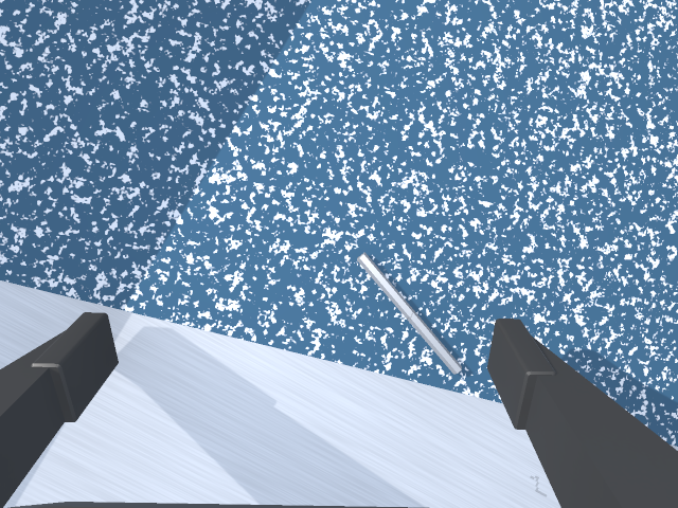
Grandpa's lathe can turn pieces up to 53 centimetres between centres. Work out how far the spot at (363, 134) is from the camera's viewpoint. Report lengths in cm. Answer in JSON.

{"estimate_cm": 13.4}

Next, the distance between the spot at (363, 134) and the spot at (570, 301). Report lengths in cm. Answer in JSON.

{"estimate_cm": 8.2}

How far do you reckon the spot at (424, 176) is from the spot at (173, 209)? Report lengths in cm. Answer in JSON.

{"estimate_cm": 7.3}

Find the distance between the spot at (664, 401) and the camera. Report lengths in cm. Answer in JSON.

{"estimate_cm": 14.4}

